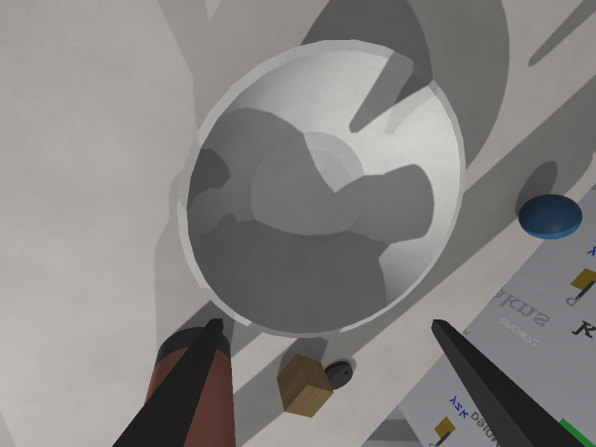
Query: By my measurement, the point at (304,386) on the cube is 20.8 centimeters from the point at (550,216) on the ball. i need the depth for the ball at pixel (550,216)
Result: 17.8 centimeters
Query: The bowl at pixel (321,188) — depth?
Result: 14.4 centimeters
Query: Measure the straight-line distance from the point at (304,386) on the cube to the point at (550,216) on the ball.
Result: 20.8 centimeters
